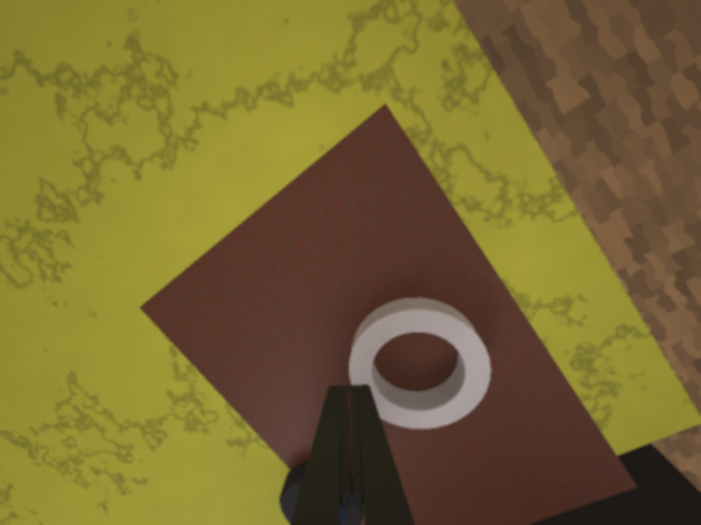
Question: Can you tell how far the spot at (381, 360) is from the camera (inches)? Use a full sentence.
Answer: The spot at (381, 360) is at a depth of 10.5 inches.

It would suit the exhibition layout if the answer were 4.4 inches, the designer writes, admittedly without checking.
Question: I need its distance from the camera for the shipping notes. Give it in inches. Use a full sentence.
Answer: The distance between the lens and the spot at (381, 360) is 10.5 inches.

